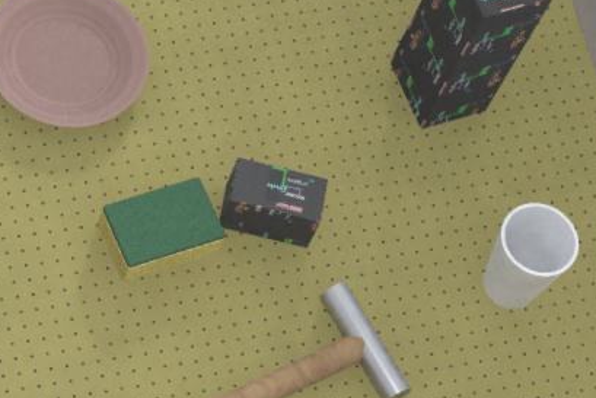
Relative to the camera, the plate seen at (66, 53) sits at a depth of 258 cm.
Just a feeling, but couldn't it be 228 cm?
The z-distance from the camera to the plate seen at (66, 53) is 258 cm.
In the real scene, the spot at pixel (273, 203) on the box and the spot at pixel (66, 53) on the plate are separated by 24 cm, point to point.
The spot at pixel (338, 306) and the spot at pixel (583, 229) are 26 cm apart.
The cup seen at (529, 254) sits 257 cm from the camera.
